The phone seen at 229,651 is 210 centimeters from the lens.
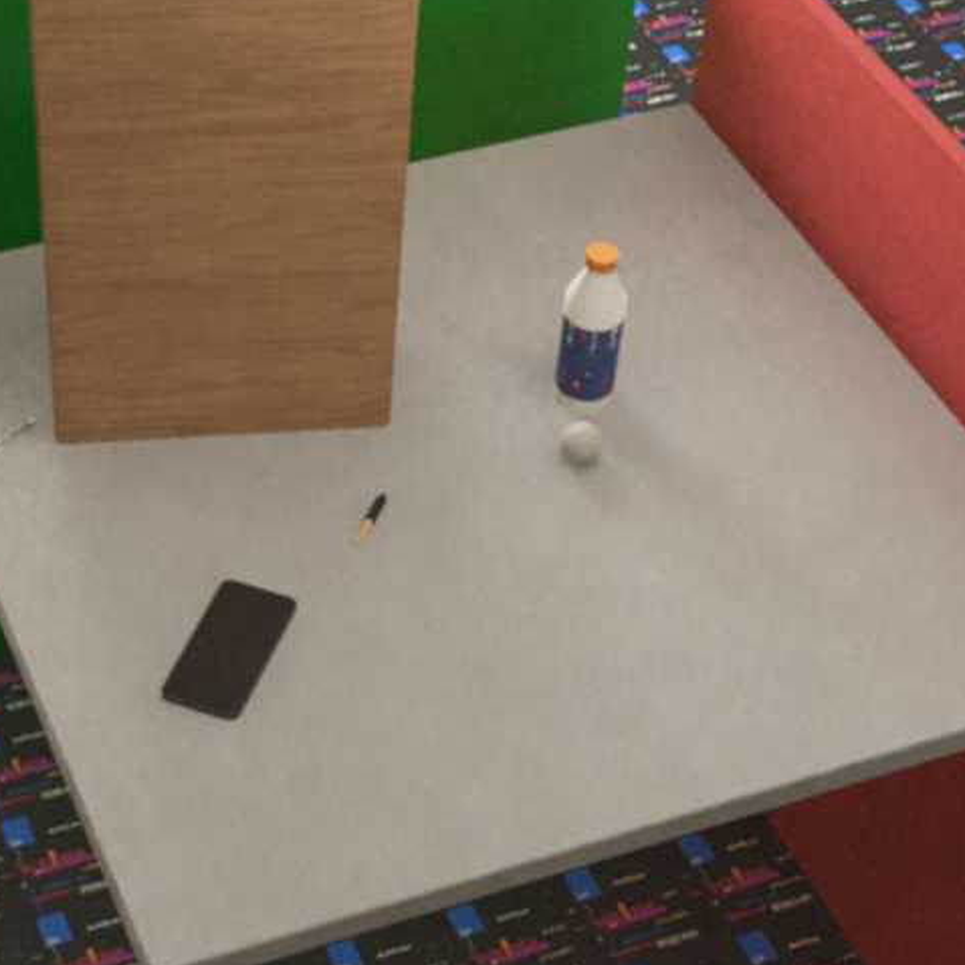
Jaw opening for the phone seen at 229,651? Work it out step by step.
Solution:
Depth ~ 210.0 cm (your figure)
Opposite edges: (194, 630), (264, 667)
Apparent size = sqrt((264 - 194)**2 + (667 - 630)**2) = 79 px
Focal length ~ 2470 px
True size = depth * apparent size / focal length = 210.0 * 79 / 2470 = 6.7 cm
